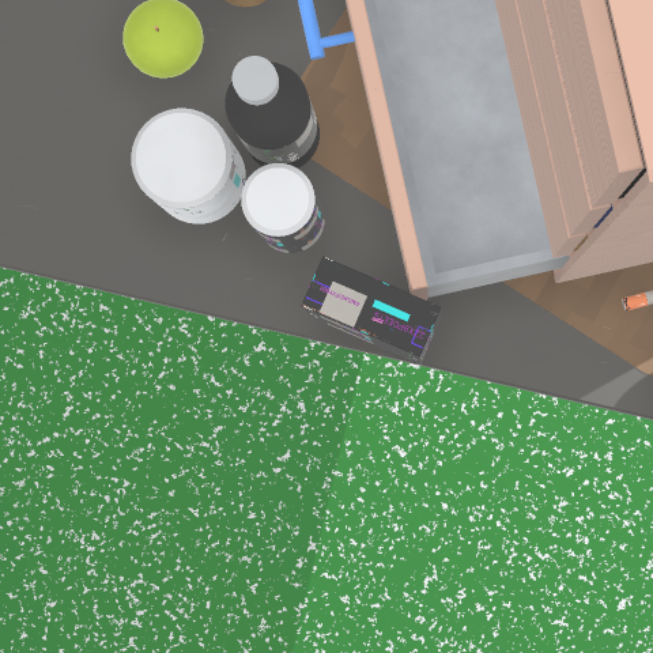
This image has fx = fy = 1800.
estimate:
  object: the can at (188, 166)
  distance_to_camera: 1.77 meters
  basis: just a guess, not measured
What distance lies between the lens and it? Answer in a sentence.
Measured from the camera, the can at (188, 166) is 1.31 meters away.
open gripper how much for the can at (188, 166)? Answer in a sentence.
The true width of the can at (188, 166) is 0.07 meters.
